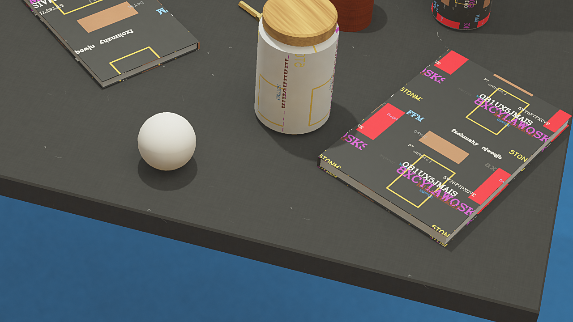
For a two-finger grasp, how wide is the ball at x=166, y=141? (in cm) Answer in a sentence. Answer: I'd estimate 5.5 centimeters.
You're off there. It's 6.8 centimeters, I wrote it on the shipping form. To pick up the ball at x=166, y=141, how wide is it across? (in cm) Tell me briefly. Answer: 6.8 centimeters wide.
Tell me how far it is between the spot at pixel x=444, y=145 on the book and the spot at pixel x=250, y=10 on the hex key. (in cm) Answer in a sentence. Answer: I get 36 centimeters.
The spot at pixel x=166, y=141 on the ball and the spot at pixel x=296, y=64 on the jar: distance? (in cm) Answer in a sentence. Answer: It comes to 17.7 centimeters.
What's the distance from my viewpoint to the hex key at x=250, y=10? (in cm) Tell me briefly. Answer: Depth: 168.9 centimeters.
